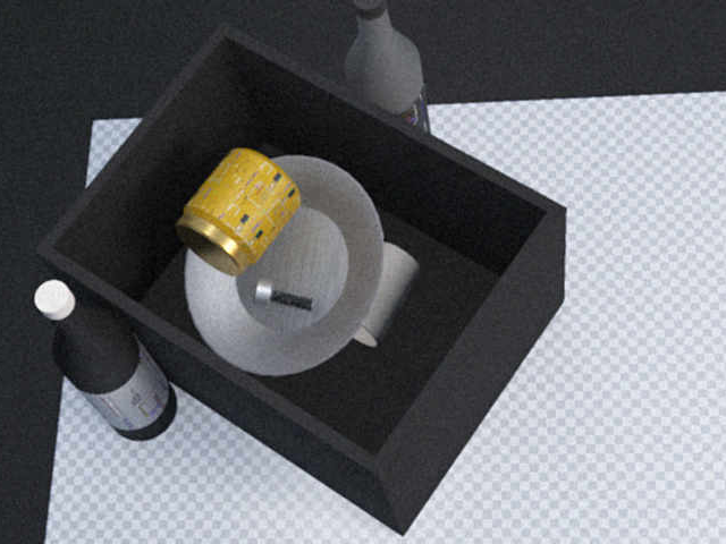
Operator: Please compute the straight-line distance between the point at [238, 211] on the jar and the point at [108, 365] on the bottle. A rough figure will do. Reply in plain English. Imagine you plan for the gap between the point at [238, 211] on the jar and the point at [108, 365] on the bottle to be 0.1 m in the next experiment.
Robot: The segment joining the point at [238, 211] on the jar and the point at [108, 365] on the bottle has a length of 0.2 m.
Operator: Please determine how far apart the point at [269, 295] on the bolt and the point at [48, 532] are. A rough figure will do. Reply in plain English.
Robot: From the point at [269, 295] on the bolt to the point at [48, 532] it is 0.3 m.
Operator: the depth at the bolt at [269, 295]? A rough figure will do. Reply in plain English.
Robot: Relative to the camera, the bolt at [269, 295] sits at a depth of 1.4 m.
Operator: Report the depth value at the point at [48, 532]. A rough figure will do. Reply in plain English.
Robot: The camera is separated from the point at [48, 532] by 1.4 m.
